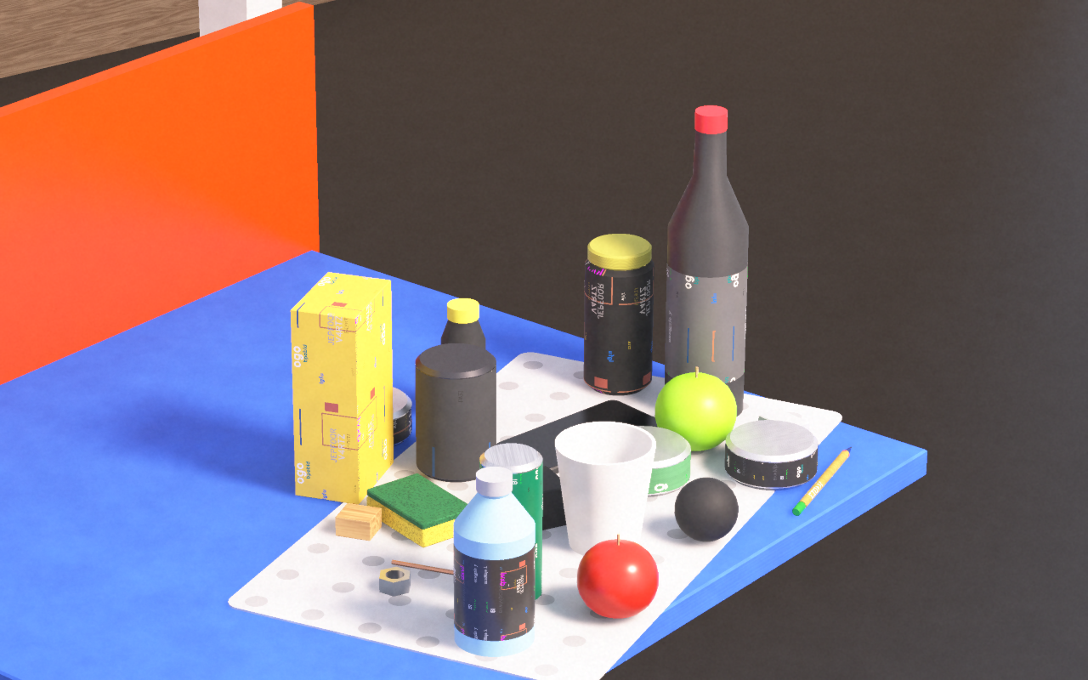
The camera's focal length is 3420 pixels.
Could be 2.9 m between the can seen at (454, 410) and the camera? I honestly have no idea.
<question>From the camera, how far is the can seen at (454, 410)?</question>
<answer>3.09 m</answer>
